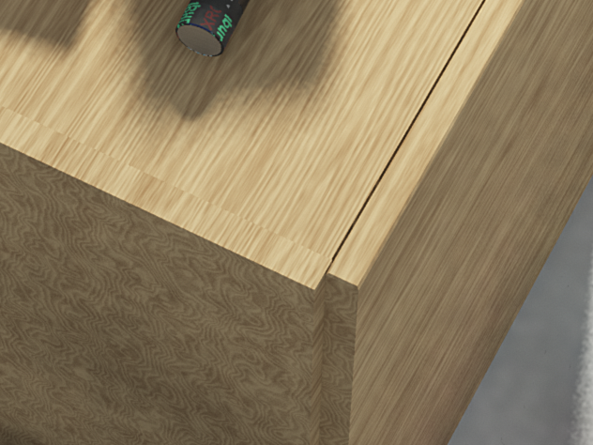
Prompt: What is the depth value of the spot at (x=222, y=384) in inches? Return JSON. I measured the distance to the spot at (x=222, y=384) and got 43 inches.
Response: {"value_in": 43}

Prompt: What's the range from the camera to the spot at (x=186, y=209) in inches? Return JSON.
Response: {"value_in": 38.9}

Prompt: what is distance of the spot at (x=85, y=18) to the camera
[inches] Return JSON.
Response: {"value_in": 40.5}

